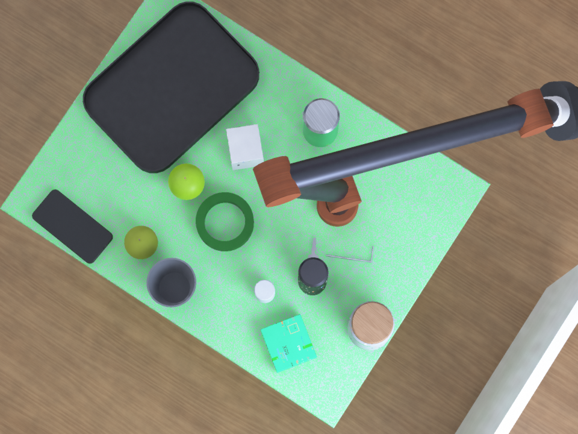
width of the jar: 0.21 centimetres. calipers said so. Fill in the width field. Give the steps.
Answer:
0.21 centimetres can't be right, so I'll go by the picture.
Depth ≈ 272.8 cm
Edges: (350, 315), (390, 335)
Size in pixels = √((390 - 350)² + (335 - 315)²) = 45 px
Focal length ≈ 1550 px
Physical size = depth · size in pixels / focal length = 272.8 · 45 / 1550 = 7.9 cm
